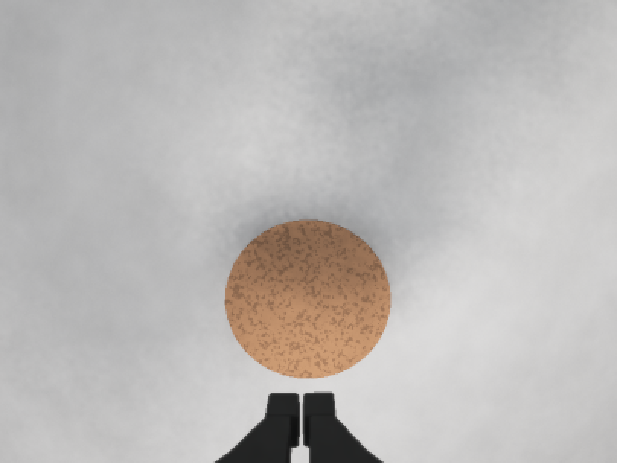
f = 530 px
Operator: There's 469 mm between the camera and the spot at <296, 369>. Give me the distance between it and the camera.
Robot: 469 mm
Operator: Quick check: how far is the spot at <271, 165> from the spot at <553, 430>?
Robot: 392 mm
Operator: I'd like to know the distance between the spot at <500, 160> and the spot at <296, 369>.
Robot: 260 mm
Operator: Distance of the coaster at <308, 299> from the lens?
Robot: 459 mm
